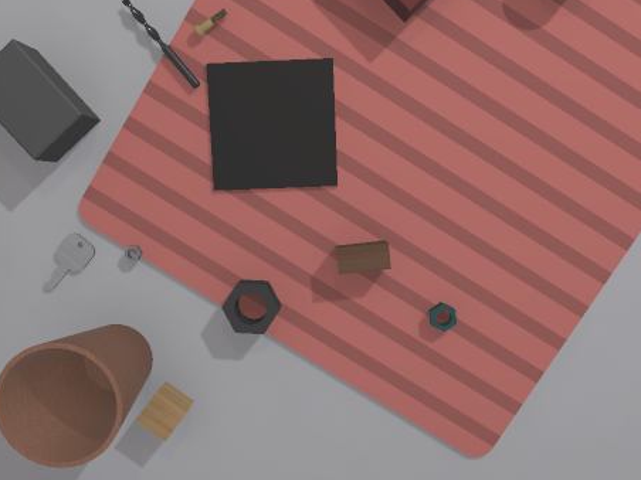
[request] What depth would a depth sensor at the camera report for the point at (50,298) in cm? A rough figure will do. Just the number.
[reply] 40
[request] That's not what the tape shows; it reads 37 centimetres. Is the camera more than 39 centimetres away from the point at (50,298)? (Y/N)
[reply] N
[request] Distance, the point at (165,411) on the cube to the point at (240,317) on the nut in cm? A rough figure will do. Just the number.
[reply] 7
